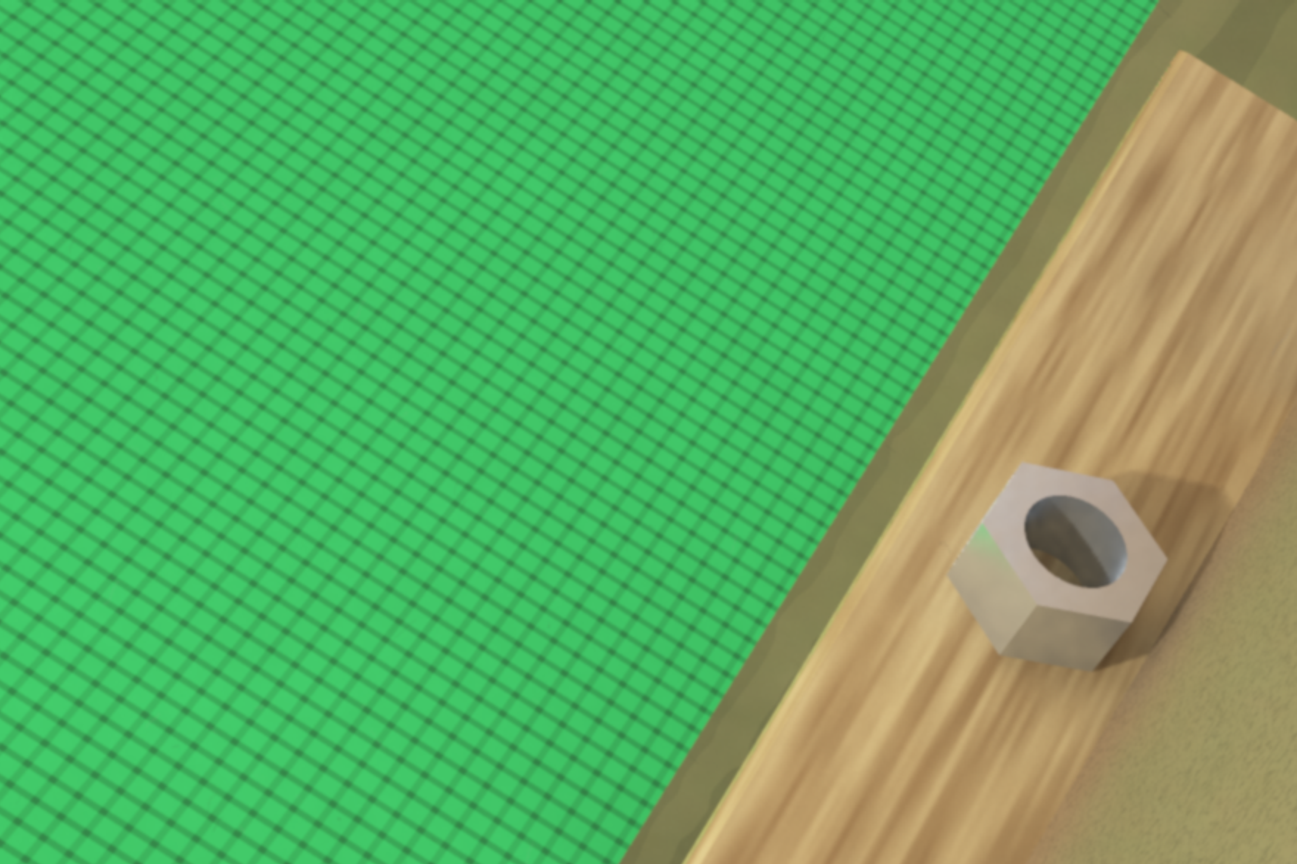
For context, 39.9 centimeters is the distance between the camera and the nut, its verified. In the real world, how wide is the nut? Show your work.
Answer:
Distance ≈ 39.9 cm (from the question)
Endpoints: (984, 519), (1132, 618)
Size in the image = √((1132 − 984)² + (618 − 519)²) = 178 px
Focal length ≈ 2800 px
Real size = distance × size in the image ÷ focal length = 39.9 × 178 ÷ 2800 = 2.5 cm
